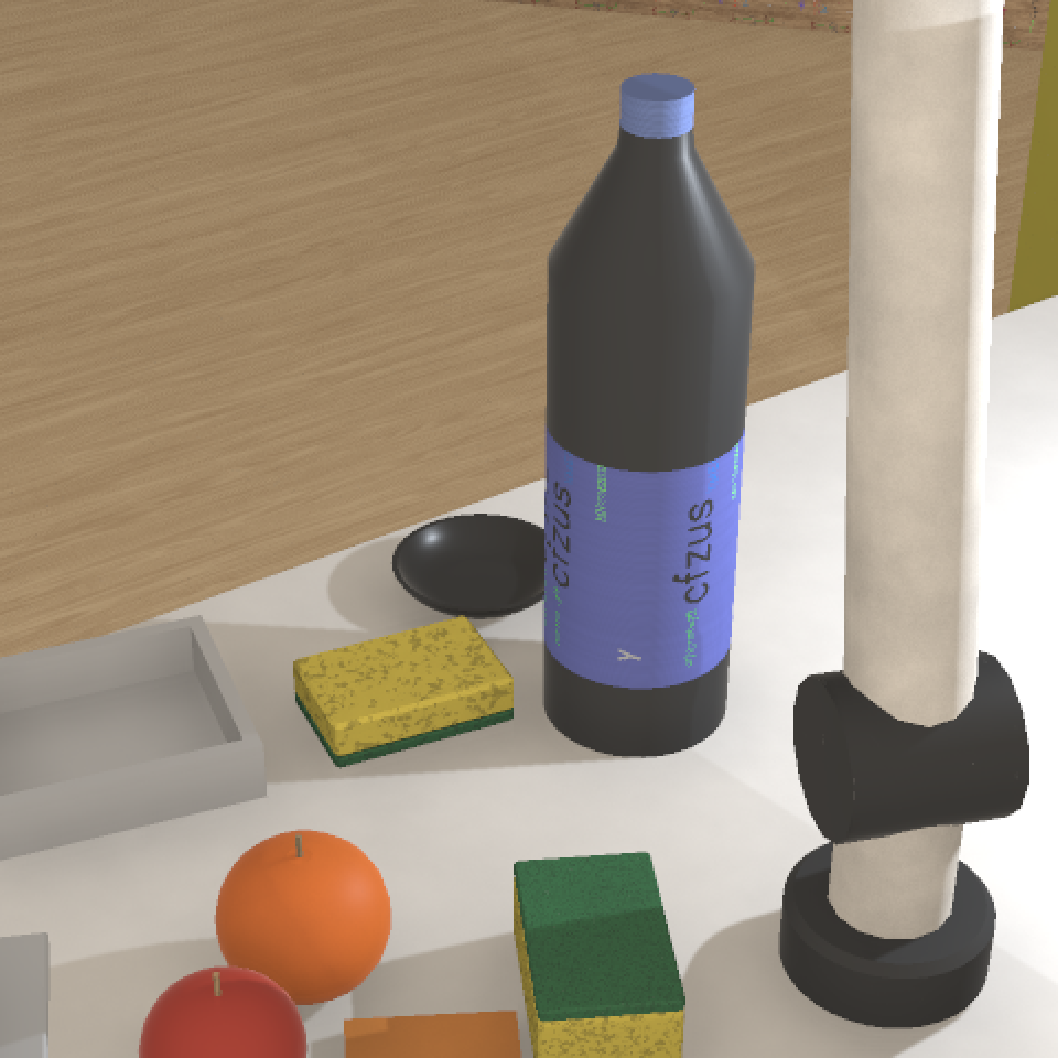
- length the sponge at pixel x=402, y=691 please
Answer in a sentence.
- It measures roughly 9.4 centimeters.
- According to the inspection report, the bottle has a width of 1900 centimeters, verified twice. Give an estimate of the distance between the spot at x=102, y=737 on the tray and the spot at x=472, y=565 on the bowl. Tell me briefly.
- Straight line: 22.3 centimeters.
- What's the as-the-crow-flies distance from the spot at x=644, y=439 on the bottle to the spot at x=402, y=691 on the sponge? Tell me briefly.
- Somewhere around 18.2 centimeters.
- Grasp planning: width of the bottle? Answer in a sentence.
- That 1900 centimeters doesn't fit this picture. I'd estimate 8.4 centimeters.
